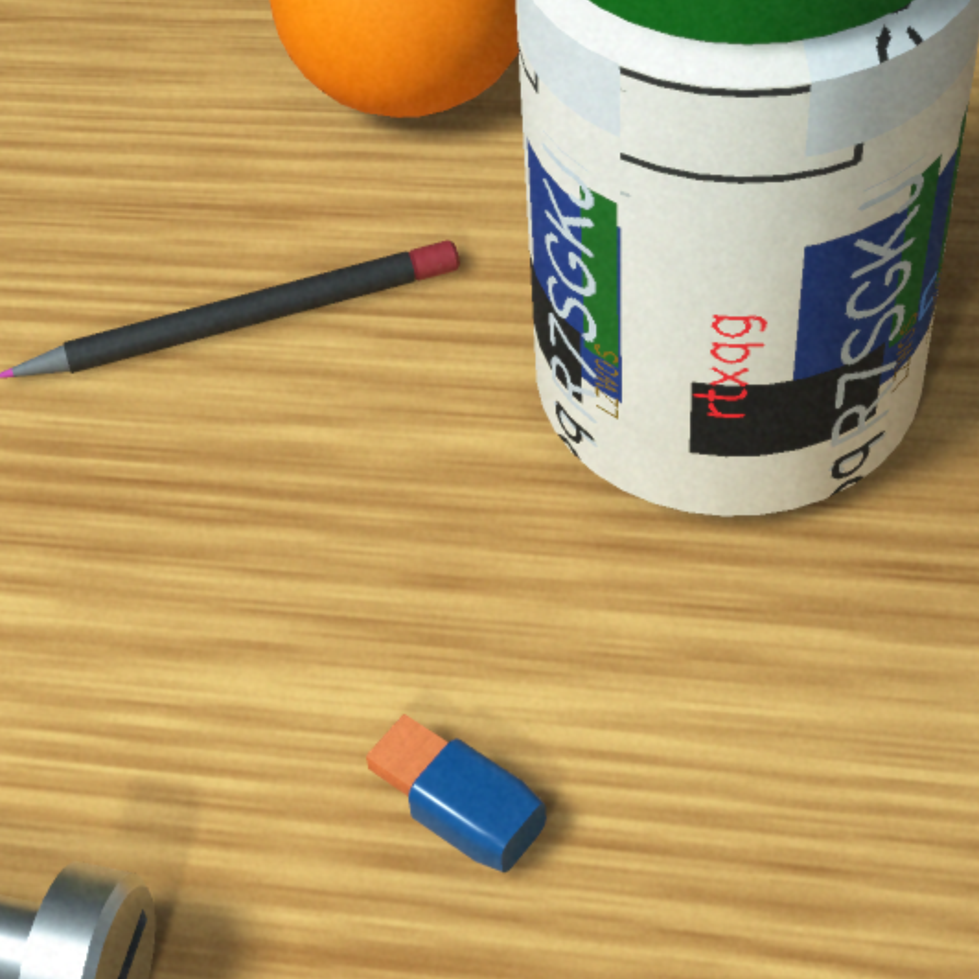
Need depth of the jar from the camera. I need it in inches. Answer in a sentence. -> It's roughly 15.1 inches from the lens.
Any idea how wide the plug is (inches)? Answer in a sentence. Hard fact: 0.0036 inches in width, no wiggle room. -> About 0.7 inches, going by the photo. Is 0.0036 inches a typo?
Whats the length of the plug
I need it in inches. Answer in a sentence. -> I make the plug about 1.5 inches.
